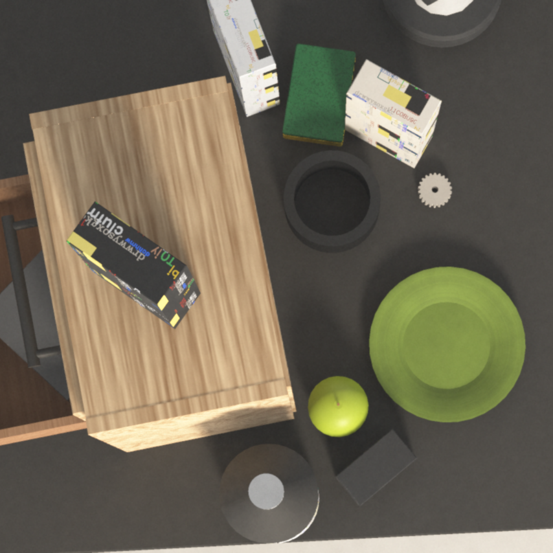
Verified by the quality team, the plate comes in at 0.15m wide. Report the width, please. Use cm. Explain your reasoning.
Physical size ≈ 15.0 cm (given)
No estimate is needed, so the answer is 15.0 cm.
